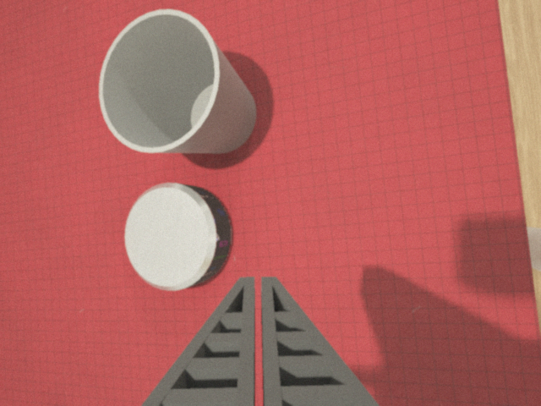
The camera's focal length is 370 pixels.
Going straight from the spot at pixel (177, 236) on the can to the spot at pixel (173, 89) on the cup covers 11.7 cm.
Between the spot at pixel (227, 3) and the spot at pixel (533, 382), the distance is 35.7 cm.
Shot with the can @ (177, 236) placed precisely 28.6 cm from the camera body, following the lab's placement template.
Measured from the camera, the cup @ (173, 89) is 29.6 cm away.
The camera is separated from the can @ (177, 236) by 28.6 cm.
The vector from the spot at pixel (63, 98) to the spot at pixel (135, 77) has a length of 16 cm.
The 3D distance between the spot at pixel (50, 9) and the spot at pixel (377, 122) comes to 35.7 cm.
